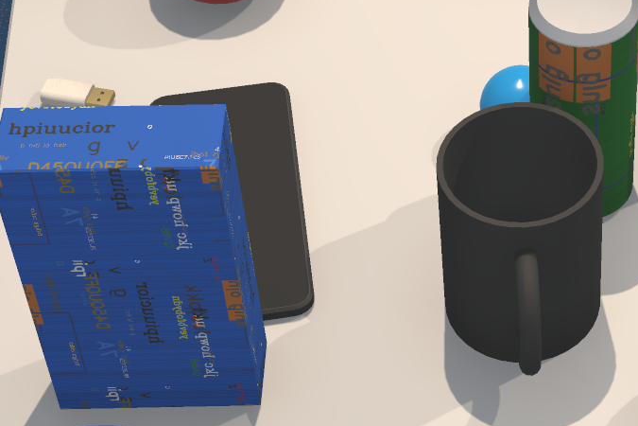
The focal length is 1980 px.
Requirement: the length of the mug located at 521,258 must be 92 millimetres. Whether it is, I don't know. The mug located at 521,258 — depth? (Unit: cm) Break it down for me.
True span ~ 12.5 cm
Opposite edges: (519, 102), (519, 368)
Span in pixels = 368 - 102 = 266 px
Depth = focal length * true span / span in pixels = 1980 * 12.5 / 266 = 93.0 cm
